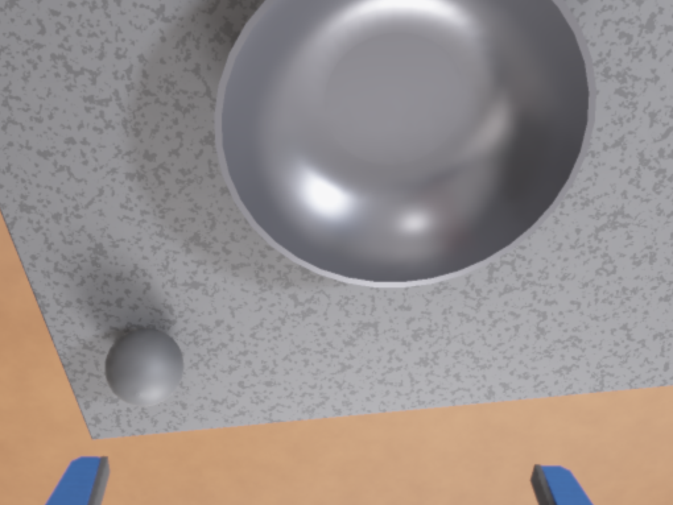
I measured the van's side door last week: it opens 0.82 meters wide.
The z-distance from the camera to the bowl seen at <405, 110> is 0.346 meters.
